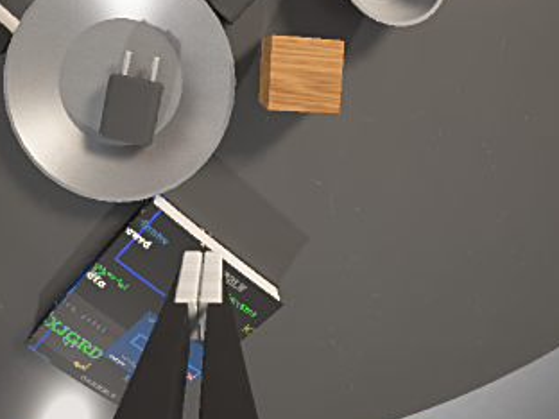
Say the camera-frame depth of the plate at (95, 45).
22.9 centimetres.
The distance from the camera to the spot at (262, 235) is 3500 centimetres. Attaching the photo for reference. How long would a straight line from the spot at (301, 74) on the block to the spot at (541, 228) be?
32.1 centimetres.
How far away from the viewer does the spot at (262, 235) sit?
Roughly 30.6 centimetres. The 3500 centimetres figure must have the wrong number or unit.
